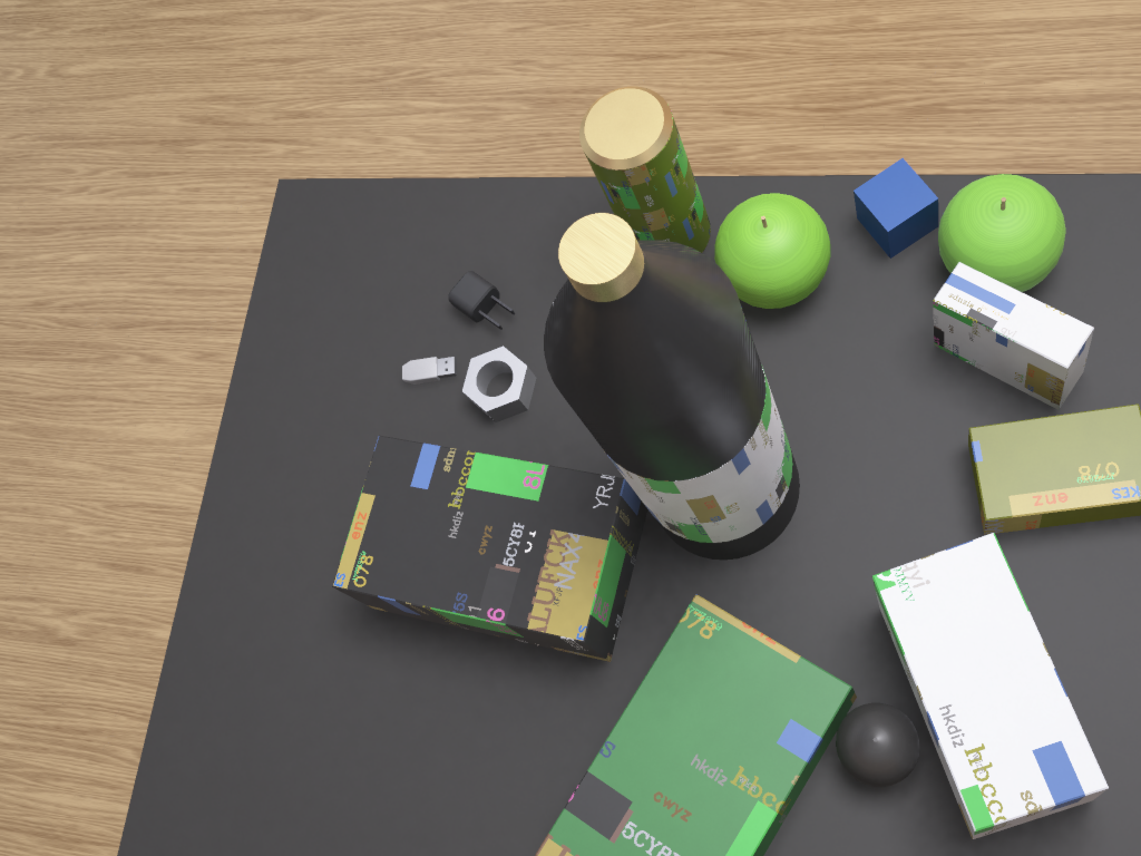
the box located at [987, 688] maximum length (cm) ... 13.1
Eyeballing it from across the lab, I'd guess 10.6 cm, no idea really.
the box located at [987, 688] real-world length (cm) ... 13.1
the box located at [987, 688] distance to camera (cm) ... 62.7
